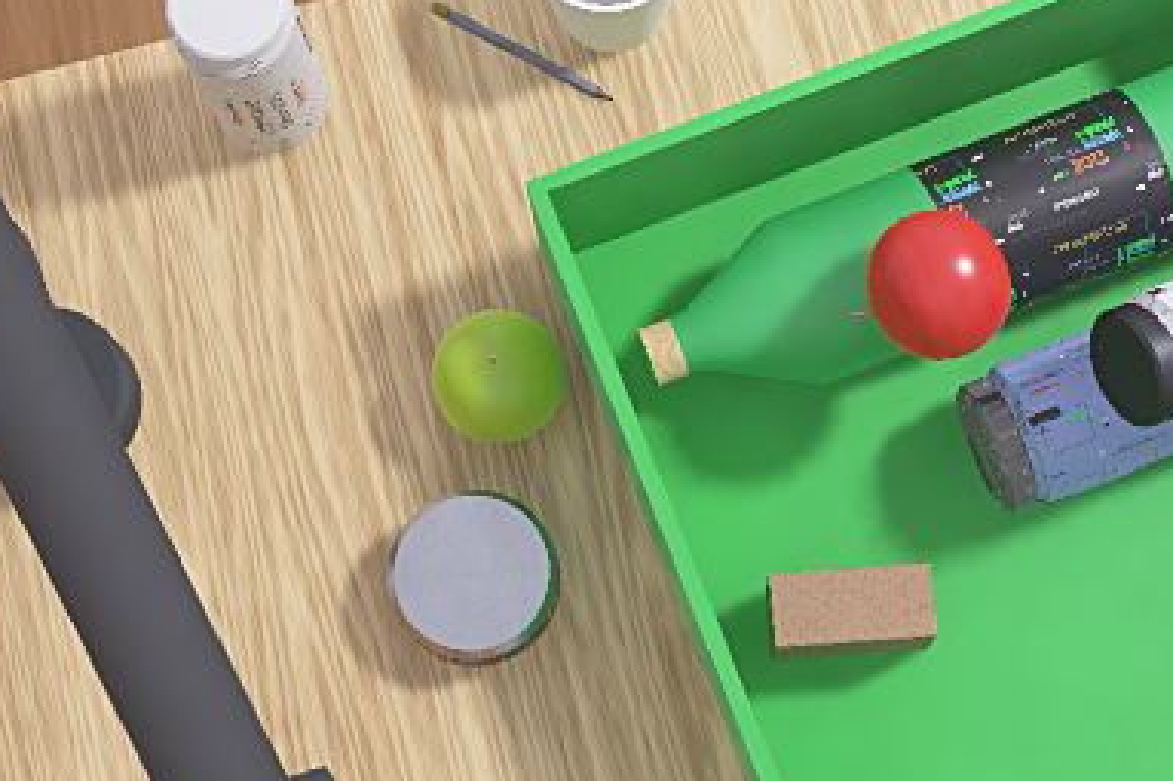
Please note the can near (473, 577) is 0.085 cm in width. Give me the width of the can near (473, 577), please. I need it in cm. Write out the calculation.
0.085 cm can't be right, so I'll go by the picture.
Depth ≈ 119.2 cm
Opposite edges: (387, 578), (558, 578)
Span in the image = 558 - 387 = 171 px
Focal length ≈ 2420 px
Actual span = depth * span in the image / focal length = 119.2 * 171 / 2420 = 8.4 cm
